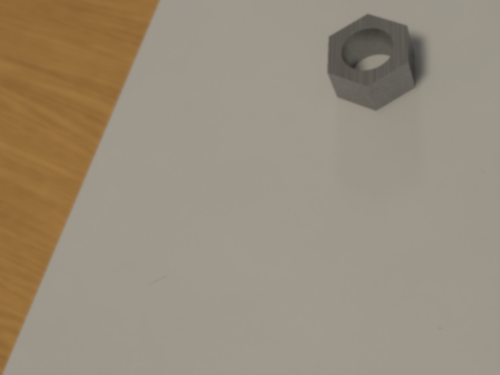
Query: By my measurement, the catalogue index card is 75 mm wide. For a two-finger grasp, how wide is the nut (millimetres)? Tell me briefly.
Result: Width-wise, the nut comes in at 20 mm.
